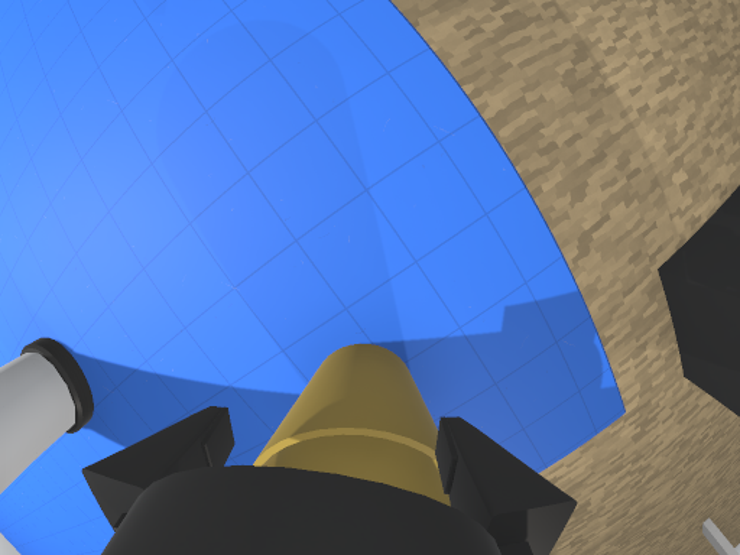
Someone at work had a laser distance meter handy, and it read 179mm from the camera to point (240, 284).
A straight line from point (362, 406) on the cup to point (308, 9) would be 183mm long.
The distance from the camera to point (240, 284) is 179mm.
